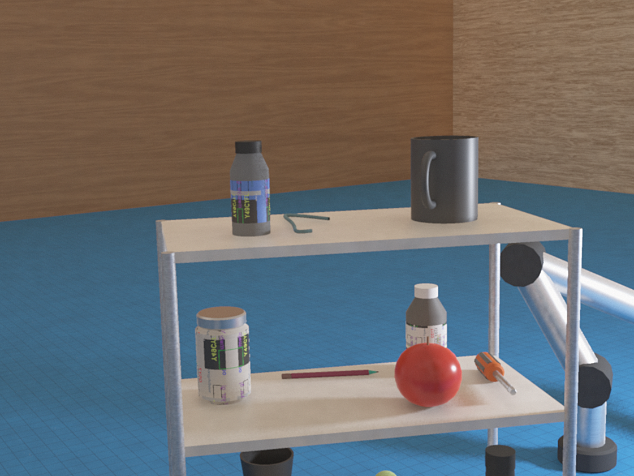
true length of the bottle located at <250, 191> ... 10.6cm
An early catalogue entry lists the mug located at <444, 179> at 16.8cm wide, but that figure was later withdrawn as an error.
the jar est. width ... 6.3cm
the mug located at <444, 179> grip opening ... 7.8cm
